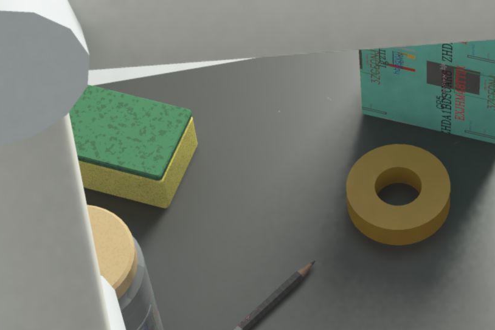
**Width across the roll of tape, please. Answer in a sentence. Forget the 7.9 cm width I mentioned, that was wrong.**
The roll of tape measures 6.9 cm across.

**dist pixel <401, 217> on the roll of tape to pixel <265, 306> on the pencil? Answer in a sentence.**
A straight line from pixel <401, 217> on the roll of tape to pixel <265, 306> on the pencil would be 10.8 cm long.

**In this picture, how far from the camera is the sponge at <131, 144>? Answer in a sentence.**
The scene depth at the sponge at <131, 144> is 109.8 cm.

